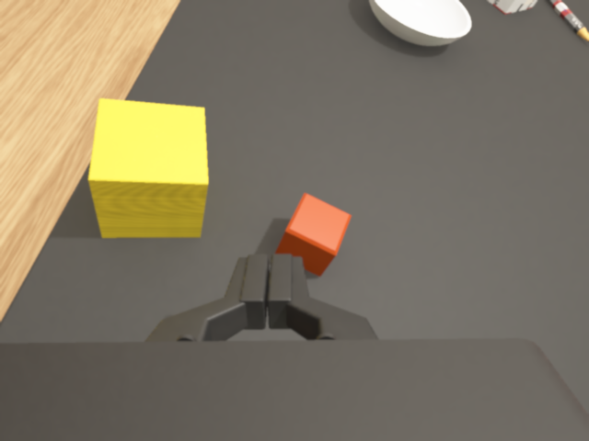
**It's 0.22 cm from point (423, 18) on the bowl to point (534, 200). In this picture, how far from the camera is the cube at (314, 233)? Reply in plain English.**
Its depth is about 0.203 m.

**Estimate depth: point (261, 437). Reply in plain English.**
It's roughly 0.072 m from the lens.

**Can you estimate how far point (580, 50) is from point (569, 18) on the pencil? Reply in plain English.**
My estimate is 0.055 m.

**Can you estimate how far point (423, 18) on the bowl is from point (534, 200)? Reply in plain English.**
About 0.218 m, going by the photo. Is 0.22 cm a typo?

